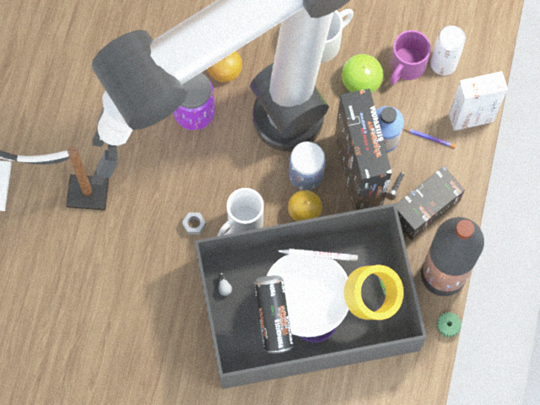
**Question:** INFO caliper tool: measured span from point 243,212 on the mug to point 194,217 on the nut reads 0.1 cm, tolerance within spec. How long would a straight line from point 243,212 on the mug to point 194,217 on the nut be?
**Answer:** It looks closer to 0.1m, so I'd double-check that 0.1 cm.

